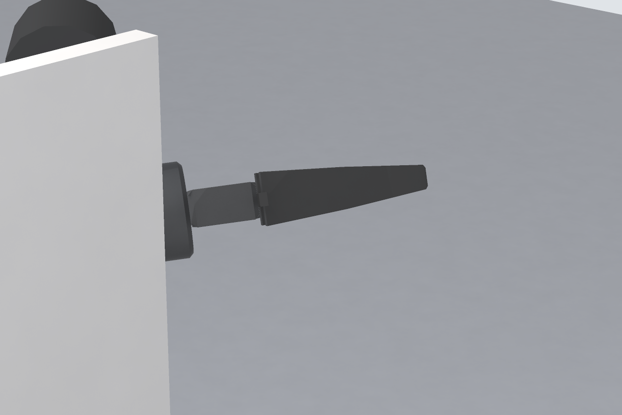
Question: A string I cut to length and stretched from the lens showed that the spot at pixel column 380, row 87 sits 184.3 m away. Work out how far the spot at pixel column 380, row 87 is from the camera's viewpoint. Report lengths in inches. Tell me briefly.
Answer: That 184.3 m doesn't fit this picture. I'd estimate 184.3 inches.

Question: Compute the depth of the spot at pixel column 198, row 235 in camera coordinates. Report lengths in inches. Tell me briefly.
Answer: Roughly 140.2 inches from the viewpoint.

